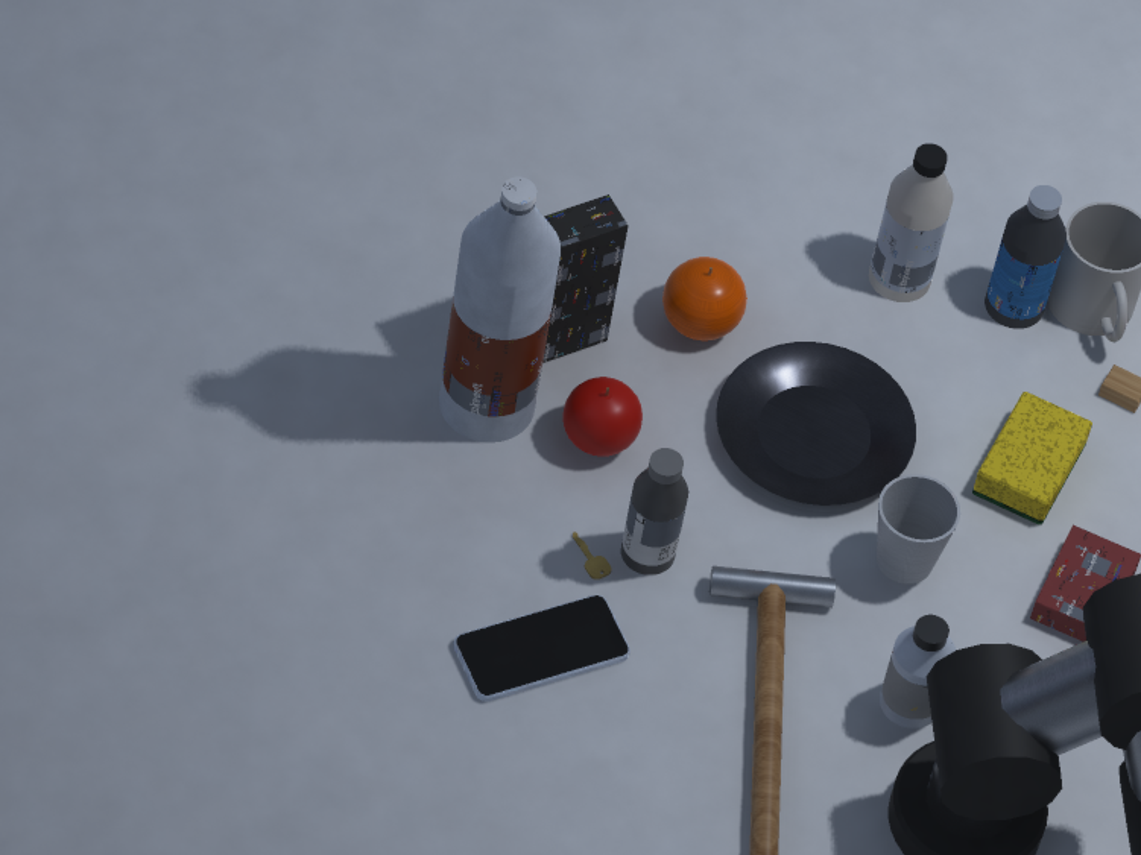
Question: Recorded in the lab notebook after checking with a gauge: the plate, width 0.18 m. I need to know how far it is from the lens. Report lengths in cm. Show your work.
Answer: Real size ≈ 18.0 cm (given)
Endpoints: (717, 423), (915, 423)
Size in the image = 915 − 717 = 198 px
Focal length ≈ 4690 px
Depth = focal length × real size / size in the image = 4690 × 18.0 / 198 = 426.4 cm
